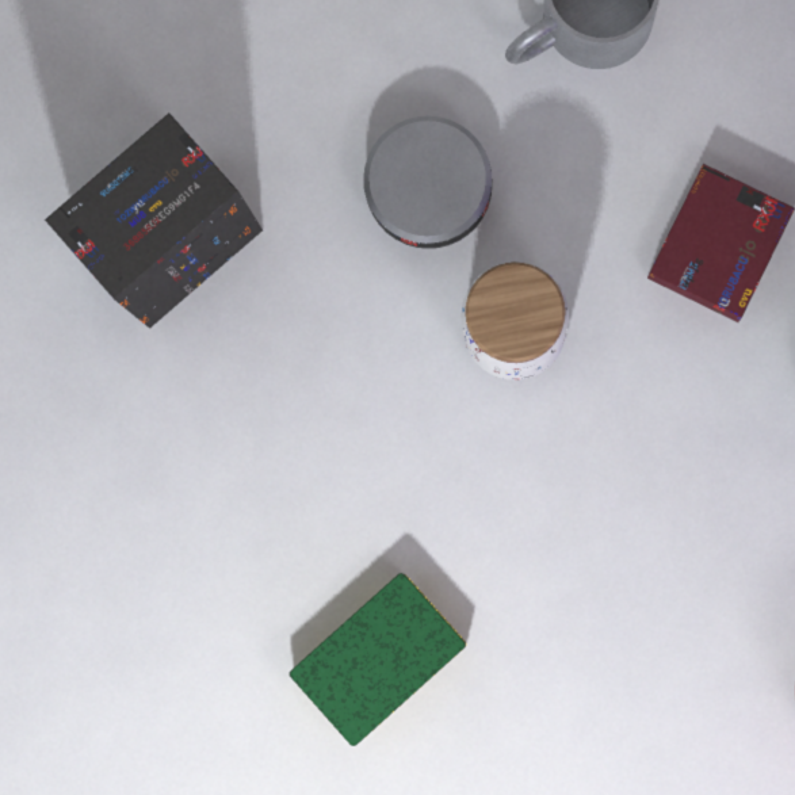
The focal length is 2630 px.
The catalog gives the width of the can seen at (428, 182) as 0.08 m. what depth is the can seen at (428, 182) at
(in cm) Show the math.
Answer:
True size ≈ 8.0 cm, as given
Edge pixels: (363, 182), (490, 182)
Size in pixels = 490 − 363 = 127 px
Distance = focal length × true size / size in pixels = 2630 × 8.0 / 127 = 165.7 cm
